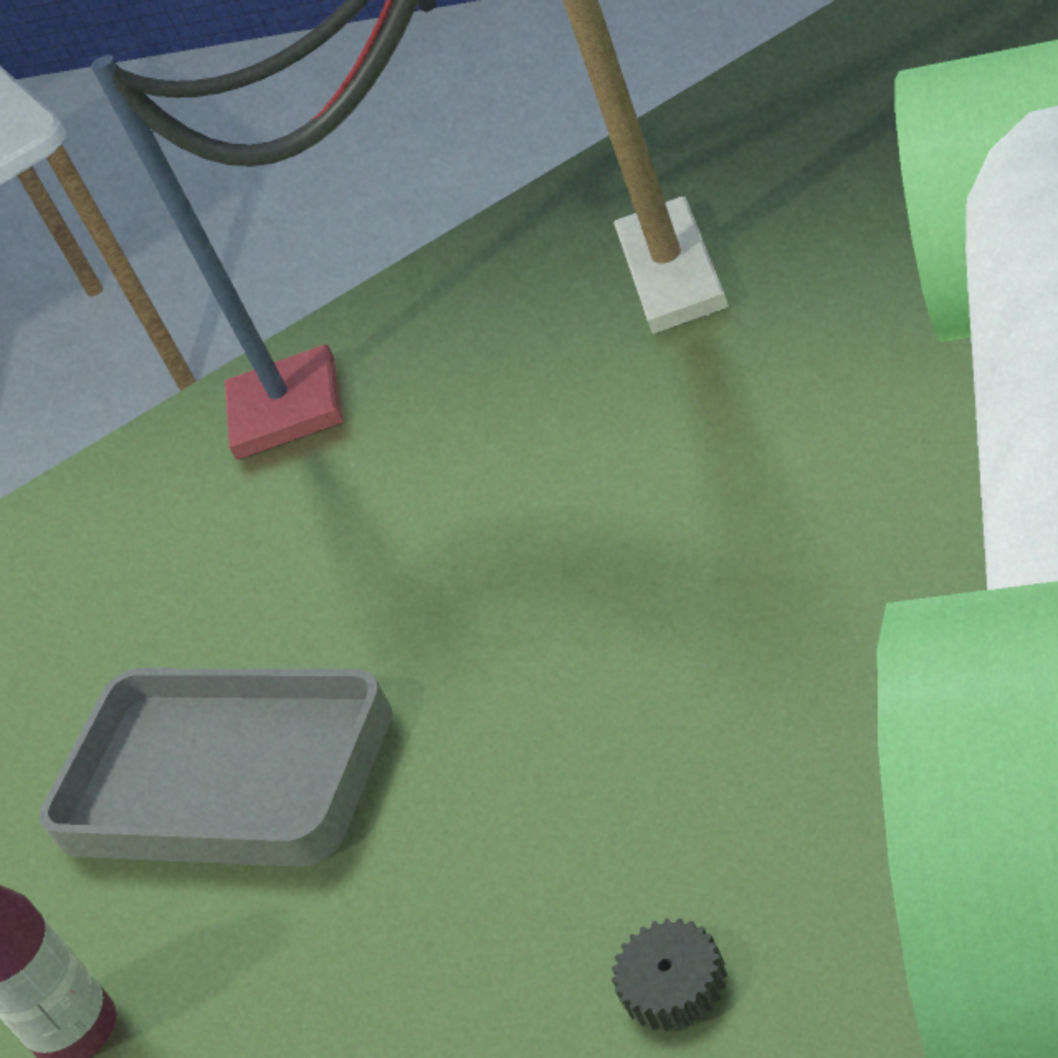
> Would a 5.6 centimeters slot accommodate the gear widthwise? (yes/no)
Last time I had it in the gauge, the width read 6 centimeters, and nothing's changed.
no
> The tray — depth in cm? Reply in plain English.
The camera is 134.4 centimeters from the tray.
